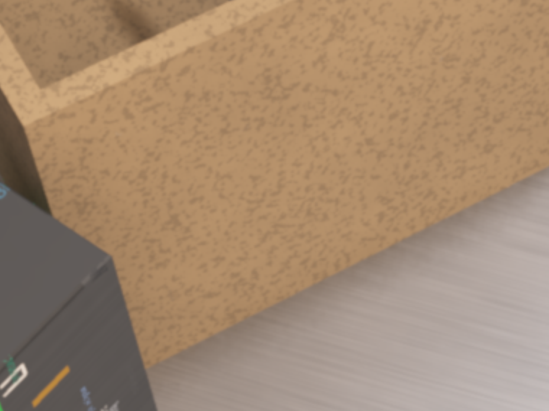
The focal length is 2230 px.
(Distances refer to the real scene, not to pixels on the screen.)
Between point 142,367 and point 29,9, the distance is 32 cm.
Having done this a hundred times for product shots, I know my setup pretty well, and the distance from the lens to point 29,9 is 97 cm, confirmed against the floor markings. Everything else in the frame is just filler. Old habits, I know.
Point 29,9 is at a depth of 97 cm.
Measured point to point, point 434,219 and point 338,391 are 8 cm apart.
